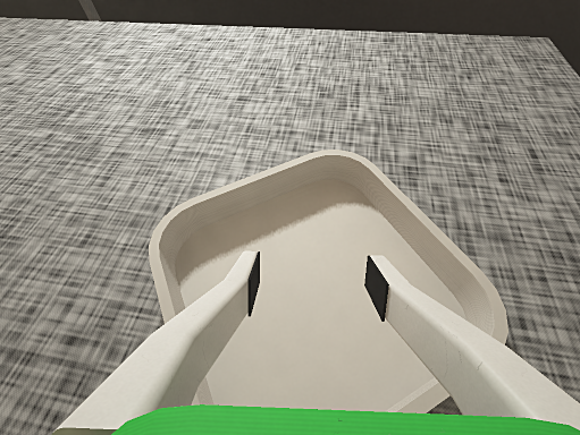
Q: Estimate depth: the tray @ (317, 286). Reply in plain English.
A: The distance between the lens and the tray @ (317, 286) is 221 millimeters.
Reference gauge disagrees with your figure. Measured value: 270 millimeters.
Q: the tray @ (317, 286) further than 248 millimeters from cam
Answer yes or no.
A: yes
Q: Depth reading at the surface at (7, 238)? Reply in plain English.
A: The camera is separated from the surface at (7, 238) by 319 millimeters.
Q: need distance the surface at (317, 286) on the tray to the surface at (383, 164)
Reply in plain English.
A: As the crow flies, the surface at (317, 286) on the tray to the surface at (383, 164) is 190 millimeters.
